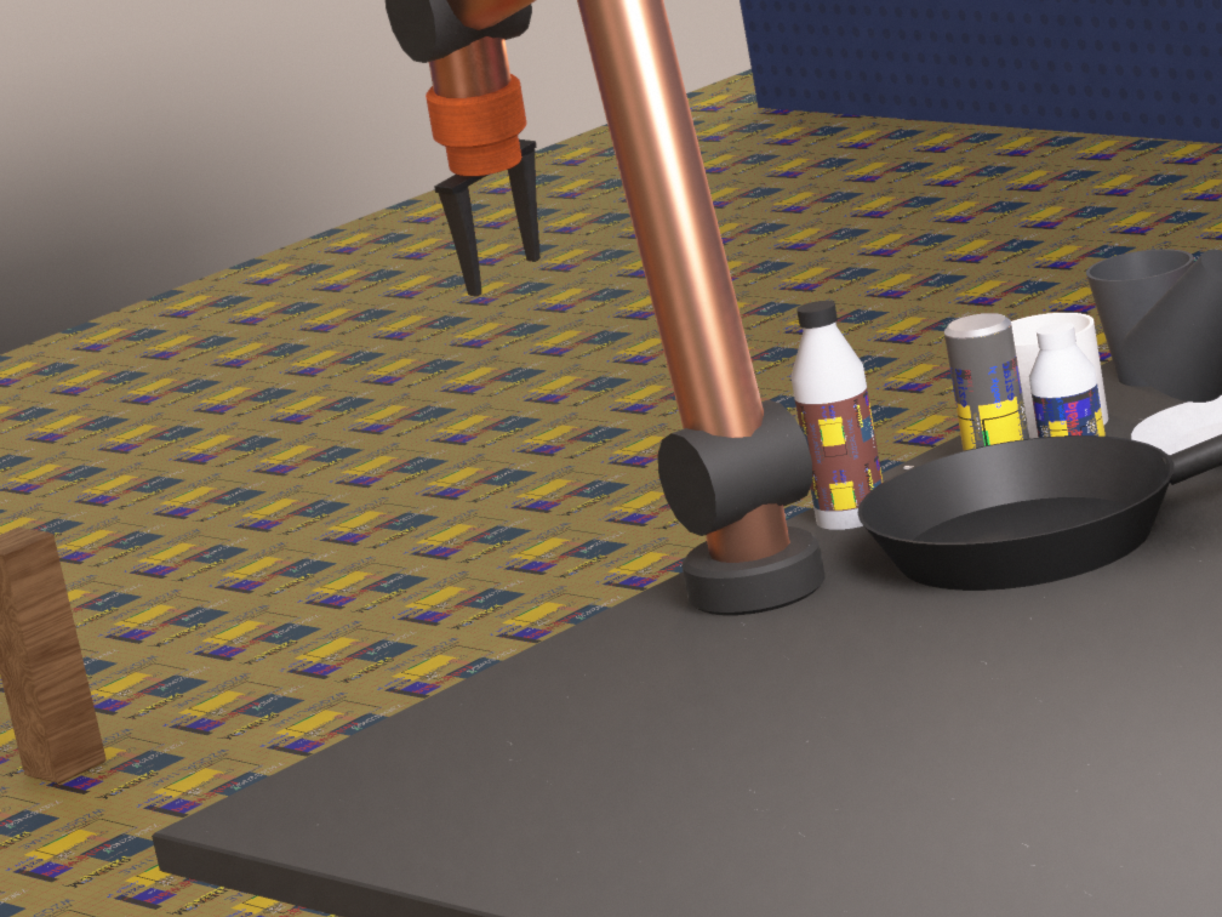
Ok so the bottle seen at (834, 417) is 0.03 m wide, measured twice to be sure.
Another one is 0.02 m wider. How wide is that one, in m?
0.05 m
